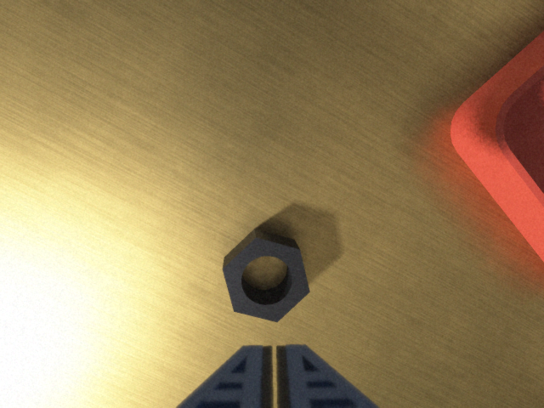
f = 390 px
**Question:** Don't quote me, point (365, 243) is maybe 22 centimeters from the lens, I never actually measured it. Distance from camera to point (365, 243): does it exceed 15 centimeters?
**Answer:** yes

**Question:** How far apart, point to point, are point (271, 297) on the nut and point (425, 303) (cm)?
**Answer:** 9

